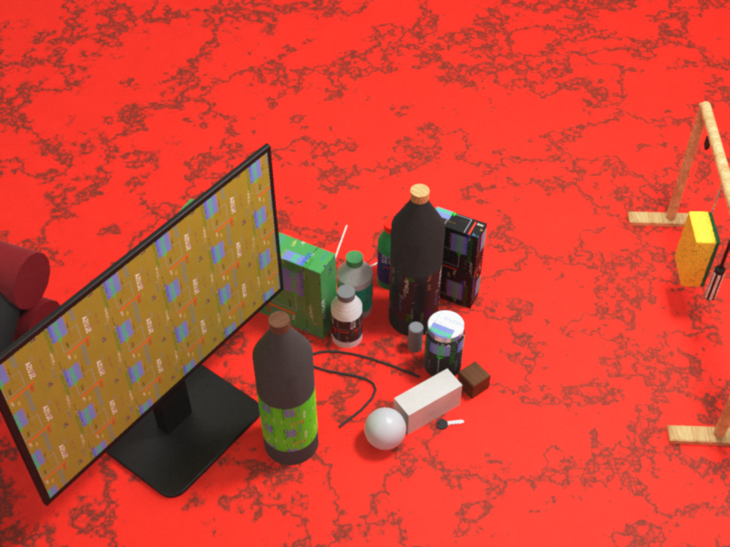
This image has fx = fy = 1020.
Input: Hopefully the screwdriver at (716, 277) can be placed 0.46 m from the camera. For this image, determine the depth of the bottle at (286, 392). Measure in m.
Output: 1.47
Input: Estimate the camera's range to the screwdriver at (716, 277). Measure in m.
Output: 1.66
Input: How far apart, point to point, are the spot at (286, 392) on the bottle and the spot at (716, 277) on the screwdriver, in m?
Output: 0.73
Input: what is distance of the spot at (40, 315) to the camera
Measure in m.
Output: 1.57
